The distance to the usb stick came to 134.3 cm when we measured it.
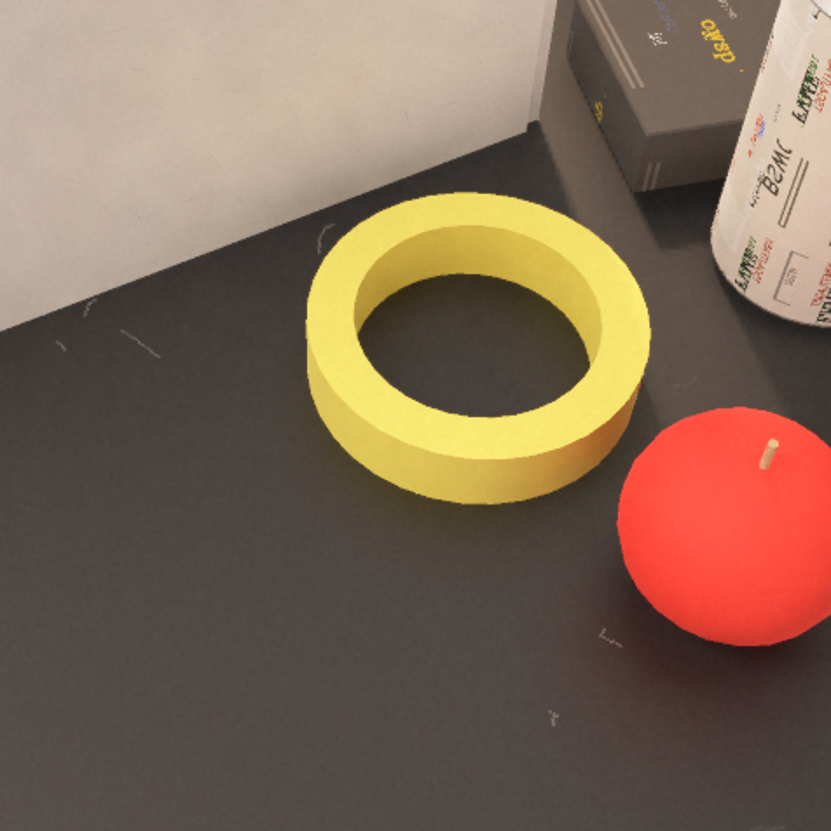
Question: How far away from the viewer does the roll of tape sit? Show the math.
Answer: Physical span ≈ 10.2 cm
Endpoints: (308, 349), (648, 349)
Span in the image = 648 − 308 = 340 px
Focal length ≈ 1450 px
Distance from the camera = focal length × physical span / span in the image = 1450 × 10.2 / 340 = 43.5 cm
